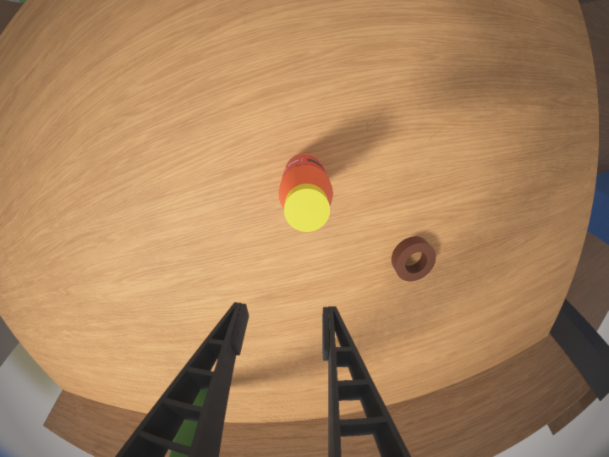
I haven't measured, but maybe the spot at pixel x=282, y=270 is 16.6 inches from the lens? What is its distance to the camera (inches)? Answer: 12.9 inches
